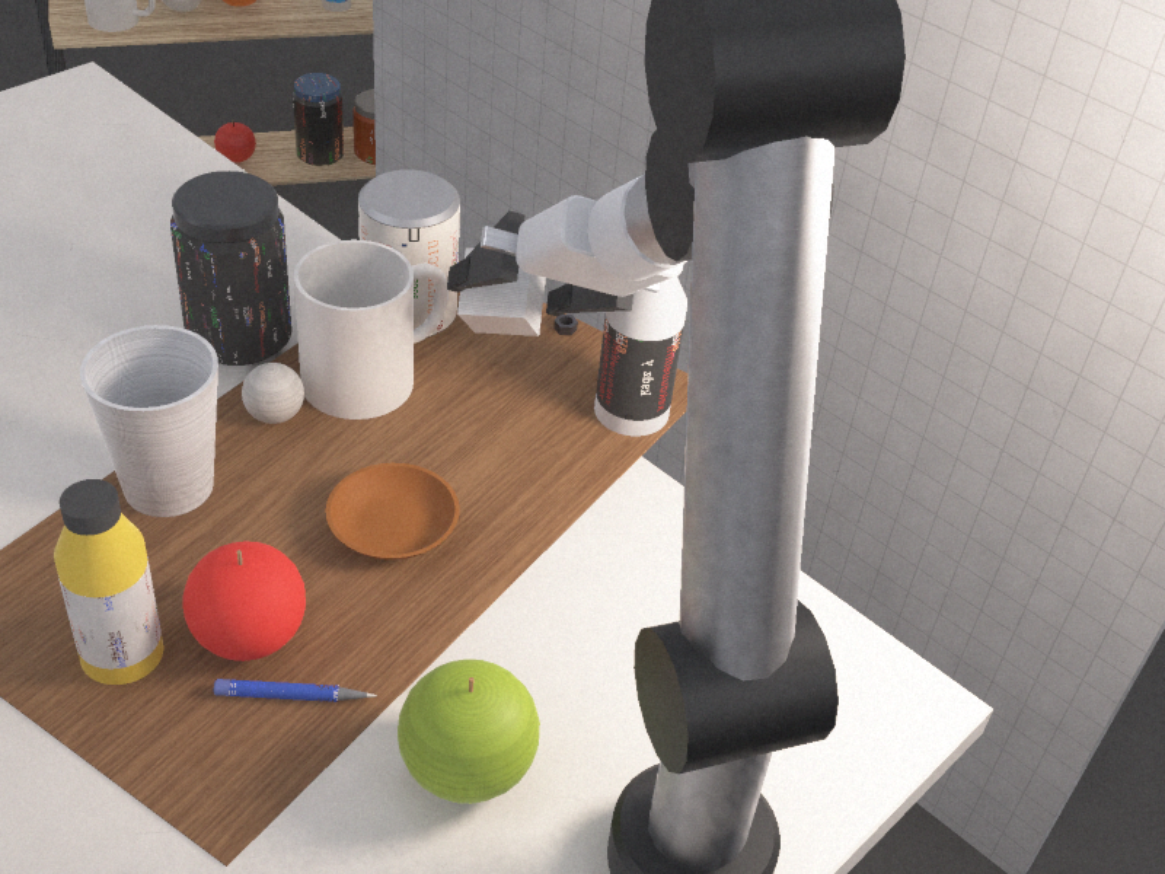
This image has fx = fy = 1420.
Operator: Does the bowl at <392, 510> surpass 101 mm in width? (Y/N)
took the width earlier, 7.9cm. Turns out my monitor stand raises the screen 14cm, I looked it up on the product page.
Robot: N
